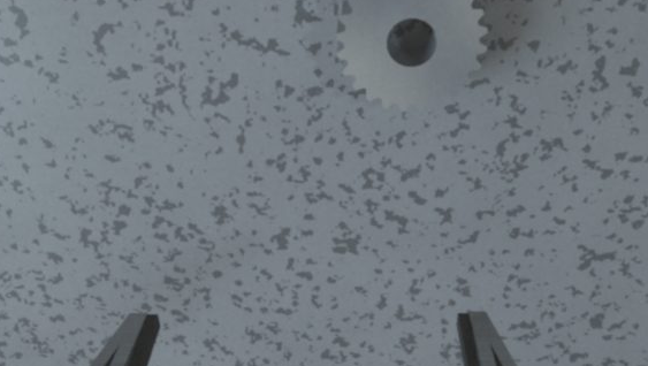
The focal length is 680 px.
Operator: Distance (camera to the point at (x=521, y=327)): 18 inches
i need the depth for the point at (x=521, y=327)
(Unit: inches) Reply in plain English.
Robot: Using the given value, 18 inches.
